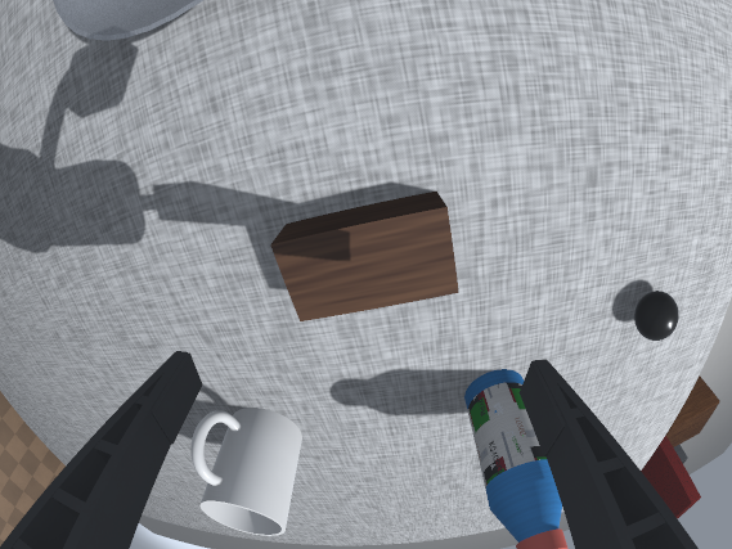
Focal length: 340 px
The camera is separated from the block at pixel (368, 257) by 16.9 cm.
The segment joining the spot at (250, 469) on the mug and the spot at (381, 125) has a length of 25.5 cm.
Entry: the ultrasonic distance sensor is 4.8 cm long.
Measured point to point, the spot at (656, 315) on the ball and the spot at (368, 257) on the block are 21.6 cm apart.
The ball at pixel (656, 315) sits 18.3 cm from the camera.
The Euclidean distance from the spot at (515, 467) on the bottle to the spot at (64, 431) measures 65.7 cm.
